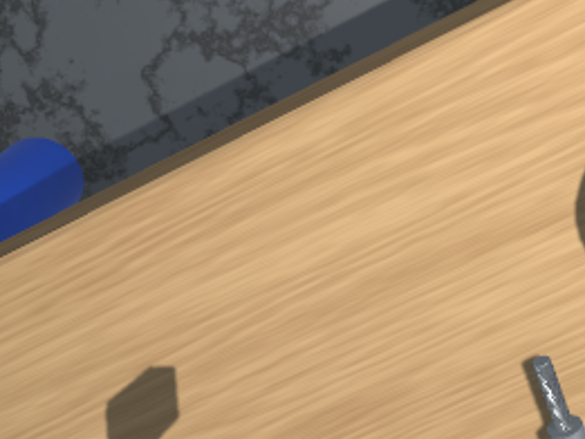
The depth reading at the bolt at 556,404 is 266 mm.
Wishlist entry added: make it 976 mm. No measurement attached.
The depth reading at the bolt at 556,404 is 266 mm.
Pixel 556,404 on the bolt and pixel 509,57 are 108 mm apart.
